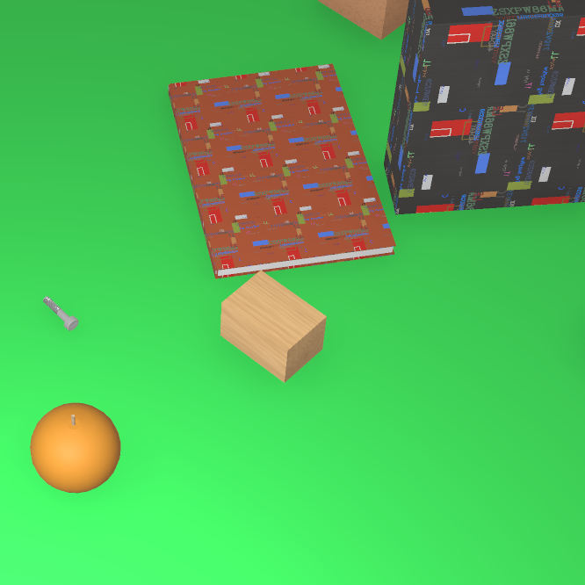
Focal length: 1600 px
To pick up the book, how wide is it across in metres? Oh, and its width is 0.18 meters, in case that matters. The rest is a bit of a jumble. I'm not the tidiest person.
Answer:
0.18 meters.
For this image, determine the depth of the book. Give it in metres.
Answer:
About 1.6 meters.
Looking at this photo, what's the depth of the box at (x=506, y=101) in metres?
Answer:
About 1.47 meters.
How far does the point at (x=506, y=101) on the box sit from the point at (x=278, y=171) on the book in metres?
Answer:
About 0.24 meters.
